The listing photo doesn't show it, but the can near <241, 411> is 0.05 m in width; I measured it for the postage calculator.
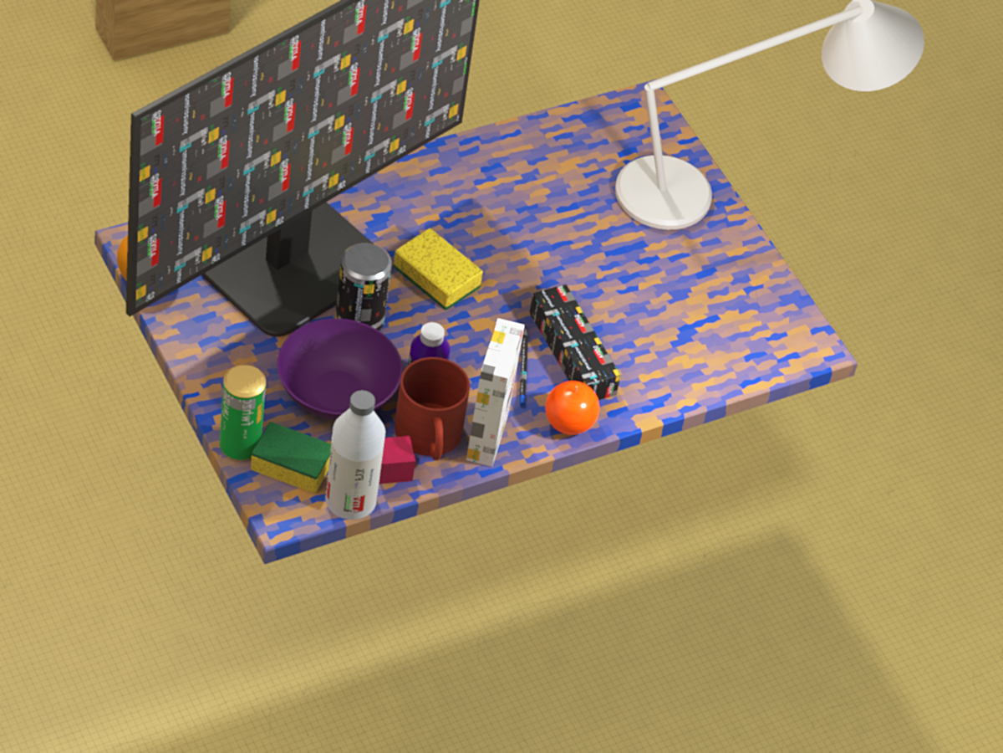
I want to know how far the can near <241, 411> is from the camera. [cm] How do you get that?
True size ~ 5.0 cm (from the question)
Opposite edges: (222, 411), (263, 413)
Size in the image = sqrt((263 - 222)**2 + (413 - 411)**2) = 41 px
Focal length ~ 3010 px
Distance = focal length * true size / size in the image = 3010 * 5.0 / 41 = 367.1 cm
